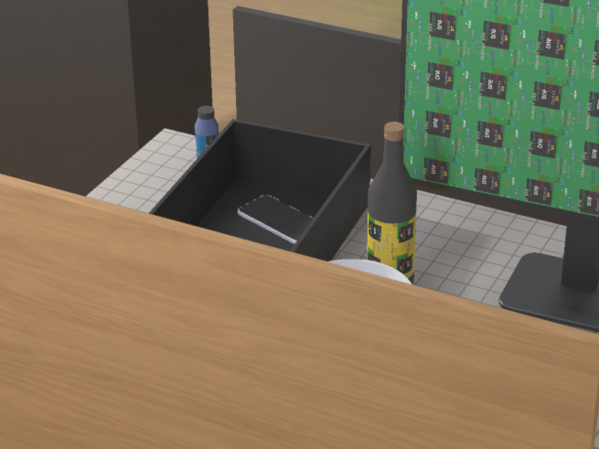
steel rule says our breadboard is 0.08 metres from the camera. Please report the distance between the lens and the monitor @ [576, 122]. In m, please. 2.36 metres
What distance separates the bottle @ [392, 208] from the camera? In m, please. 2.42 metres
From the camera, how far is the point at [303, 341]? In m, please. 2.08 metres
